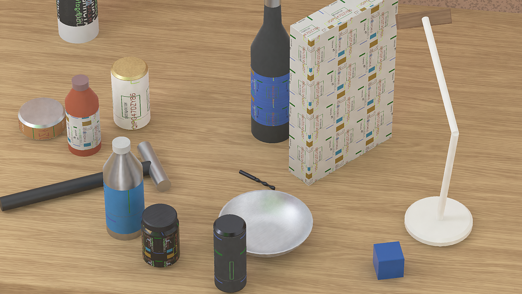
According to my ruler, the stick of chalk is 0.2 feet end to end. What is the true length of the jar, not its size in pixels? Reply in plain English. Along its longest axis, the jar measures 0.4 feet.
